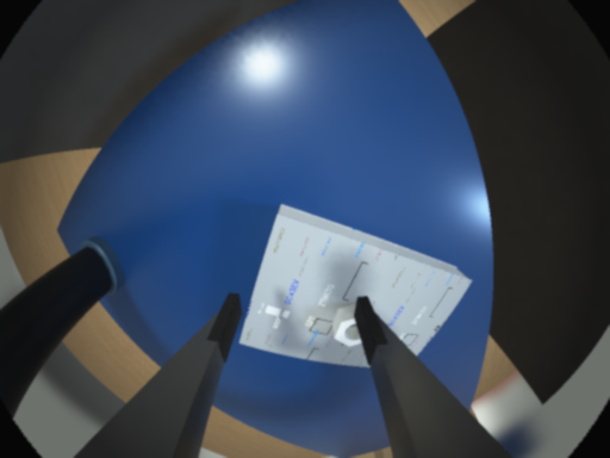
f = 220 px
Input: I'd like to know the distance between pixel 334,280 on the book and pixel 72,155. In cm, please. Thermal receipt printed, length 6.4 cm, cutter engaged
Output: 178.2cm
